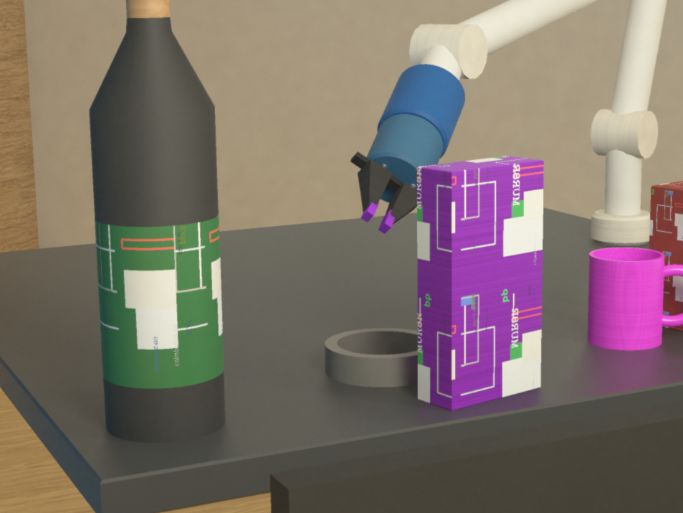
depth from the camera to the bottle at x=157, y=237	36.1 inches
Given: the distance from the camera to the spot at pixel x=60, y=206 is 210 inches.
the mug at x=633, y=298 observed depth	45.5 inches
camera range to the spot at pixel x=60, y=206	210 inches
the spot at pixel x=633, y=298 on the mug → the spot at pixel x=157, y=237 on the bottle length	17.7 inches
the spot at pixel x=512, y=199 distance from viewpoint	39.8 inches
